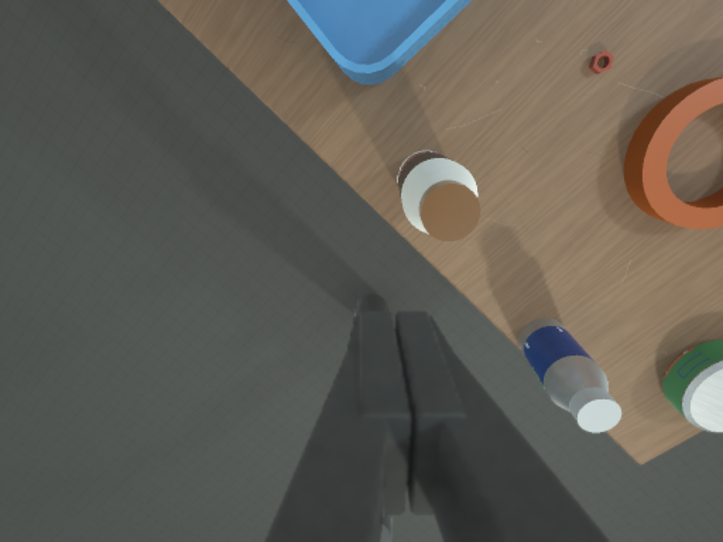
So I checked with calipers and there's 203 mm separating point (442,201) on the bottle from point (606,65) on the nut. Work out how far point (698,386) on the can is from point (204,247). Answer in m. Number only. 1.007
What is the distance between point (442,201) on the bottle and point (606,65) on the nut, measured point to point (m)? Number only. 0.203
